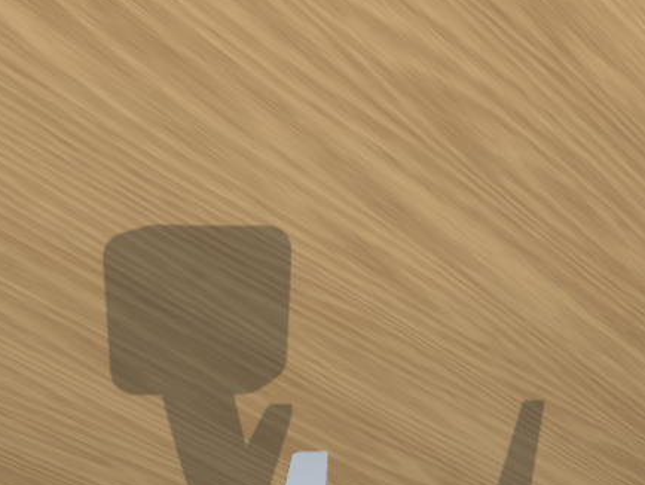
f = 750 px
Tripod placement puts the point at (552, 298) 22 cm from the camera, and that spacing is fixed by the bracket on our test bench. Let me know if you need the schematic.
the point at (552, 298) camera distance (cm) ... 22
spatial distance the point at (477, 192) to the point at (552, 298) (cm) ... 4.5
